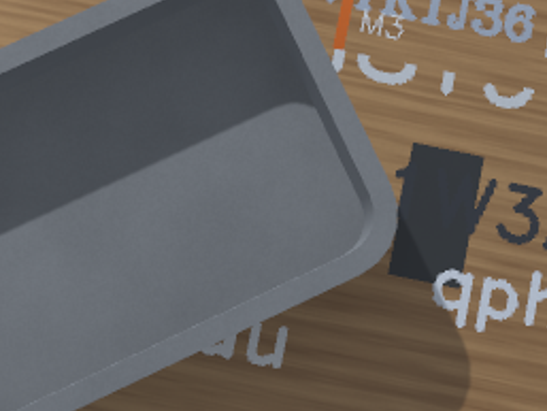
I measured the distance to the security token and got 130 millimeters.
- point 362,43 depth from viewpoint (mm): 296
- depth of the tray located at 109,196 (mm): 287
